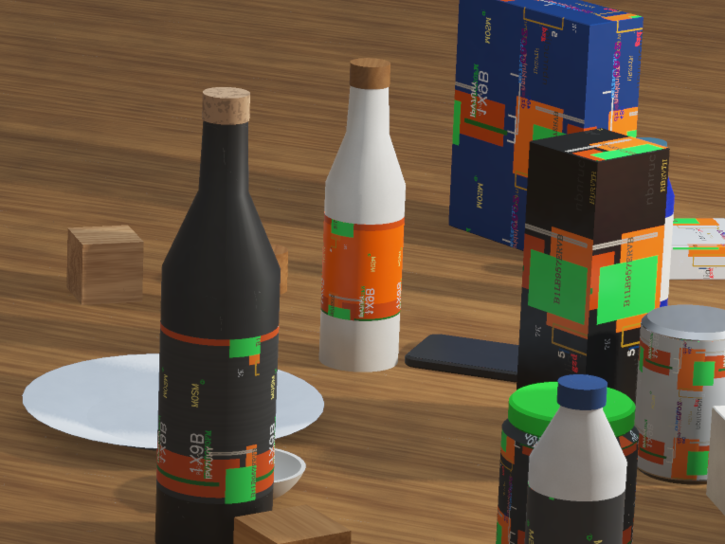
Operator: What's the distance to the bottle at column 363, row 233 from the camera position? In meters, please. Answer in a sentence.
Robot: That's 2.73 meters.
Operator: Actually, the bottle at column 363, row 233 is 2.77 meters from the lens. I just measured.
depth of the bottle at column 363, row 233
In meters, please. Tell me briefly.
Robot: 2.77 meters.
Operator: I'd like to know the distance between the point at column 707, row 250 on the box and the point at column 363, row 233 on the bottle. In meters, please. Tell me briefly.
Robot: Straight line: 0.42 meters.
